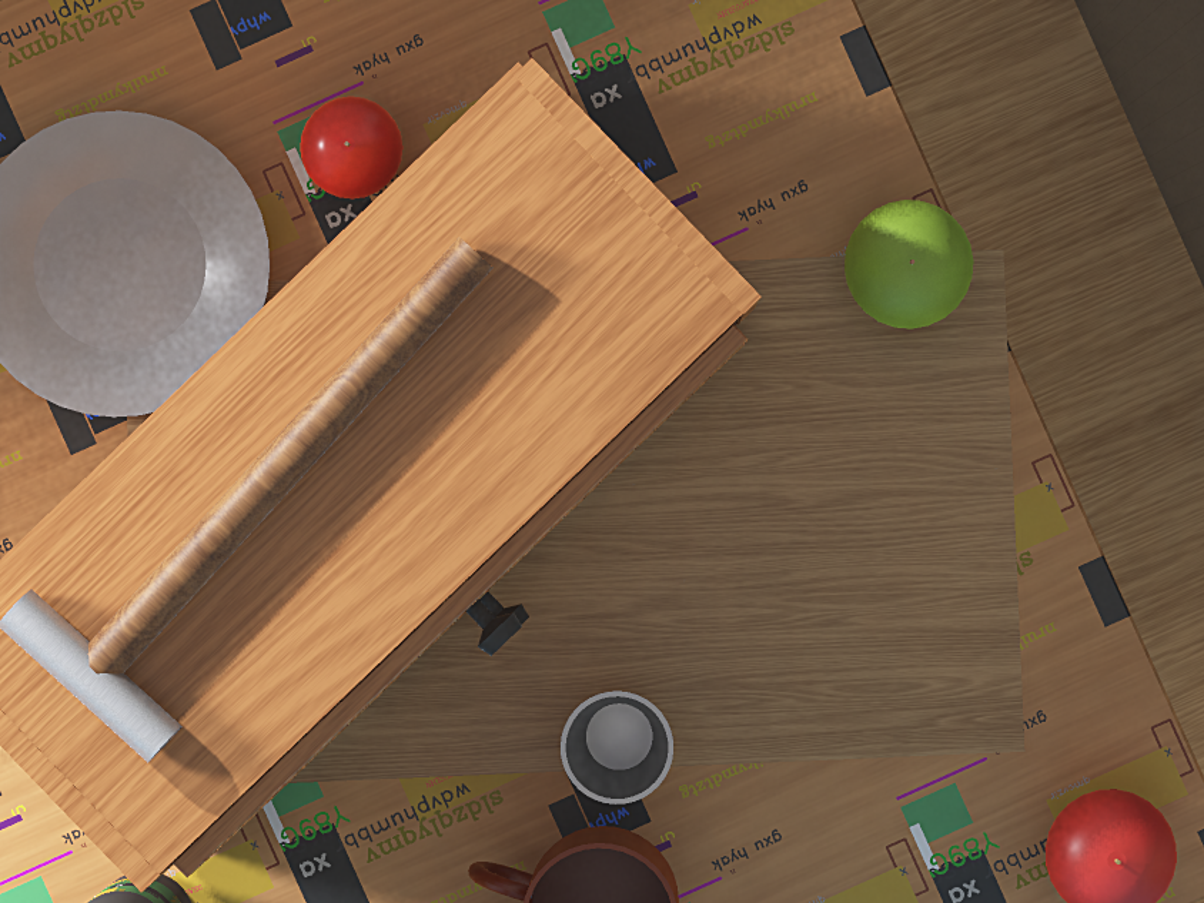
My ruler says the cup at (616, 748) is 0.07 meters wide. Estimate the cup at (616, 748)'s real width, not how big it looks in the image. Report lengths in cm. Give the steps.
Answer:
Physical size ≈ 7.0 cm (as stated)
There's nothing to calculate: the width is 7.0 cm.
